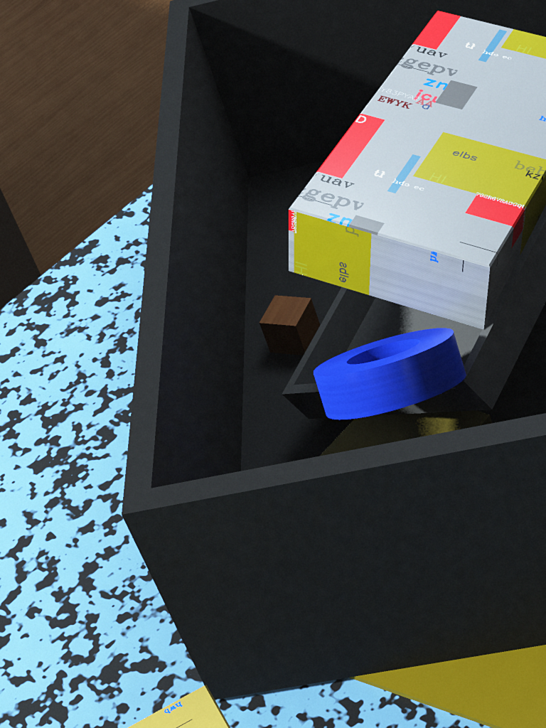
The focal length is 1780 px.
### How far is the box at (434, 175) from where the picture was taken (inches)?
30.8

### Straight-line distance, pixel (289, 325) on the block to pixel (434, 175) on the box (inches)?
5.6

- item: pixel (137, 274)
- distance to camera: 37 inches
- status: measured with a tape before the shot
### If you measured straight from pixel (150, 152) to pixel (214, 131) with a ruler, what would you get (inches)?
57.6

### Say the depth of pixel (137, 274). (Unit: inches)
37

